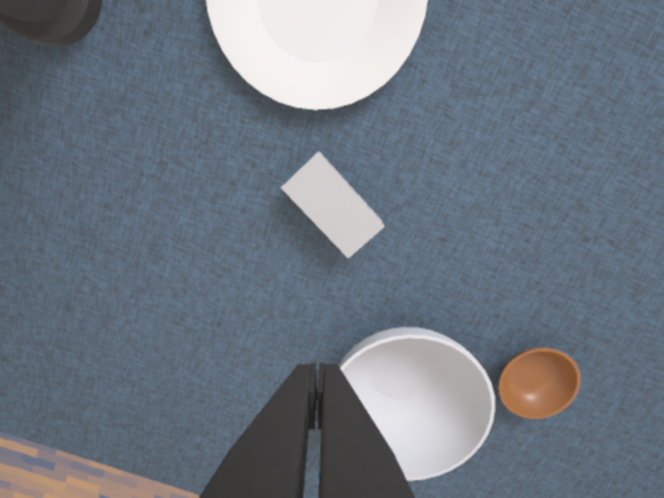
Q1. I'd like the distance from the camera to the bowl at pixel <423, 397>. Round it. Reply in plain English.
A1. It's about 41 cm away.

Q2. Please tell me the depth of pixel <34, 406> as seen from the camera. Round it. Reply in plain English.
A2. Approximately 43 cm.

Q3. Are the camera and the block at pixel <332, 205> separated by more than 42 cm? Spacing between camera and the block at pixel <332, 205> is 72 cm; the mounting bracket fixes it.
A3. yes

